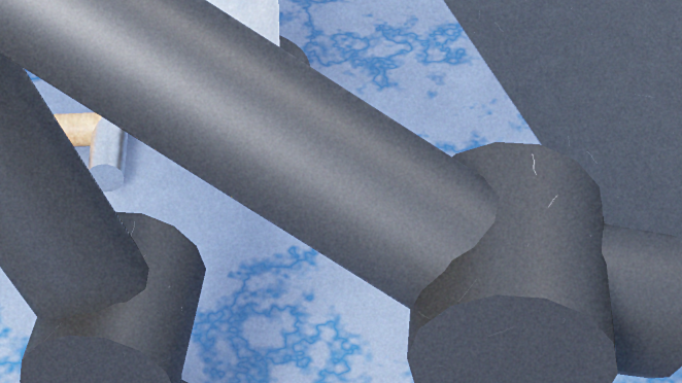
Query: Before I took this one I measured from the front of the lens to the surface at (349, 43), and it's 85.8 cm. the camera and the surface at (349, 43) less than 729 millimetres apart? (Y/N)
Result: N.
